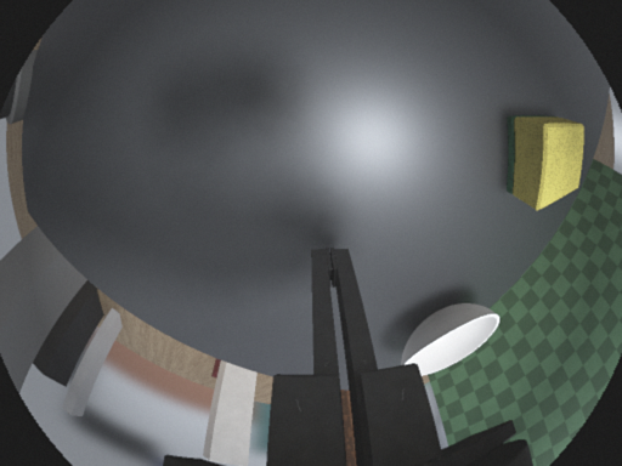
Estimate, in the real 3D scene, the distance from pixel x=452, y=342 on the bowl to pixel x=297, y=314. 18.8 cm
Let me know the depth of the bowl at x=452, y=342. 17.8 cm
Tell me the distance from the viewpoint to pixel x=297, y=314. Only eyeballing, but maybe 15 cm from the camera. 15.5 cm
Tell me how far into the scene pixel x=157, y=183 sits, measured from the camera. 9.6 cm
